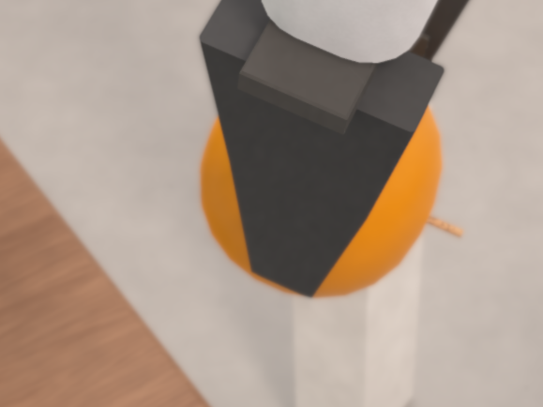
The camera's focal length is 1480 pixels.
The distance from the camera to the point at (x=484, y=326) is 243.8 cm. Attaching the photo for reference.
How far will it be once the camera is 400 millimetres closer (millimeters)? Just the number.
2038
